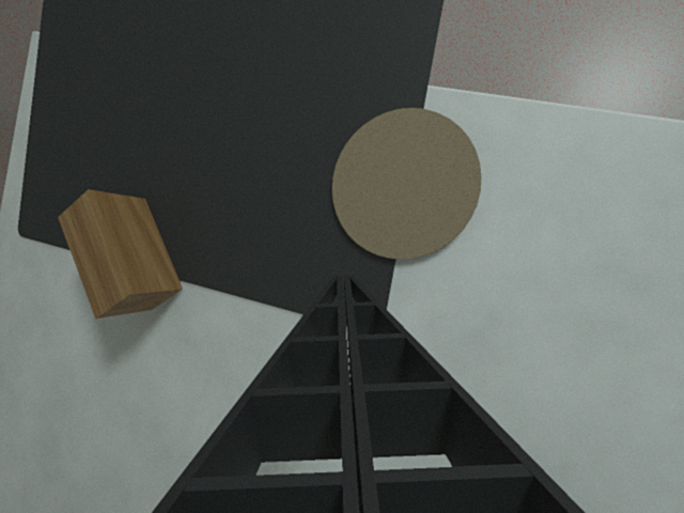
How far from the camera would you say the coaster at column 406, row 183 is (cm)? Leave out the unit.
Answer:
24.6
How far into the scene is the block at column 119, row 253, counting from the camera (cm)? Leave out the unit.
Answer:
28.5
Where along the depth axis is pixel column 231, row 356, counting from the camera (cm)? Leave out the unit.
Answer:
30.5
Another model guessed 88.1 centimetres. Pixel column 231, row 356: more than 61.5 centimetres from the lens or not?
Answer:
Nope
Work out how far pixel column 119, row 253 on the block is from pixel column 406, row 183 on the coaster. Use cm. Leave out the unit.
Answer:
22
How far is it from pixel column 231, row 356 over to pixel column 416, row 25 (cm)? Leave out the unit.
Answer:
27.7
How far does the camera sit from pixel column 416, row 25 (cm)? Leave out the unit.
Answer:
24.8
